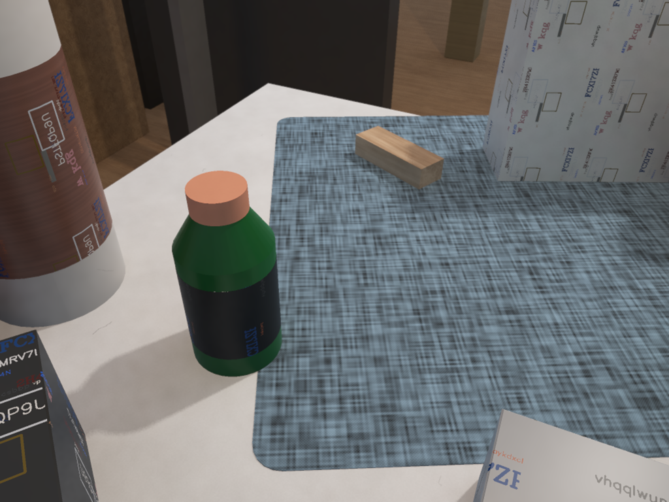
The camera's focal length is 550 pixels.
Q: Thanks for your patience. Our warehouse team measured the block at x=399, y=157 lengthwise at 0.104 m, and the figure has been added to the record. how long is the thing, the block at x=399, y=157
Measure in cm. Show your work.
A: Physical size ≈ 10.4 cm, as given
So the length is 10.4 cm.
